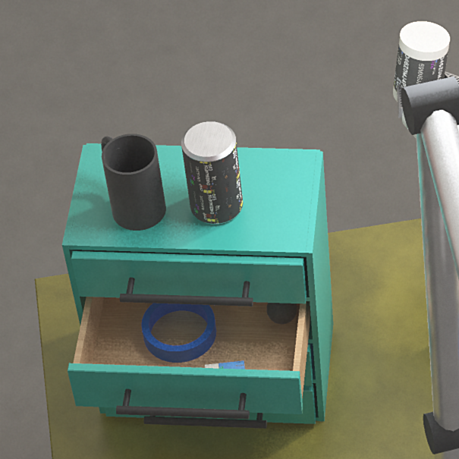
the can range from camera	2.3 m
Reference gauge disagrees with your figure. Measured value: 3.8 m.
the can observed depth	3.8 m
